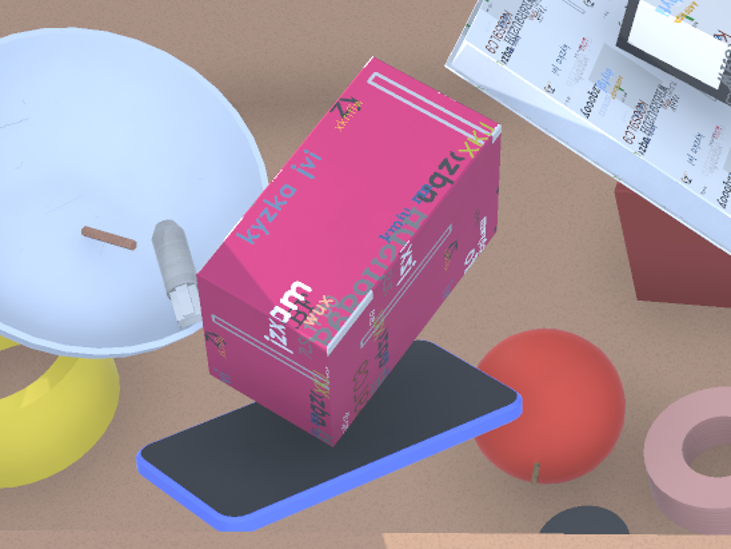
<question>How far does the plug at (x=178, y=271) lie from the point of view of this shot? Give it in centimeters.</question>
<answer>Approximately 118.1 centimetres.</answer>
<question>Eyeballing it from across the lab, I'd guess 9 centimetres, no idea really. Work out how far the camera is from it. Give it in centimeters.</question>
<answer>I'd estimate 118.1 centimetres.</answer>
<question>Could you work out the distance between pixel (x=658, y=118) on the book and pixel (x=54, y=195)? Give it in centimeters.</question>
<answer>27.9 centimetres or so.</answer>
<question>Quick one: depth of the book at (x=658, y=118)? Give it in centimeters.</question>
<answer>Roughly 113.8 centimetres.</answer>
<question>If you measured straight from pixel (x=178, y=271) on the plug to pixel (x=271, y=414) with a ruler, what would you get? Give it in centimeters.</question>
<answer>It comes to 8.6 centimetres.</answer>
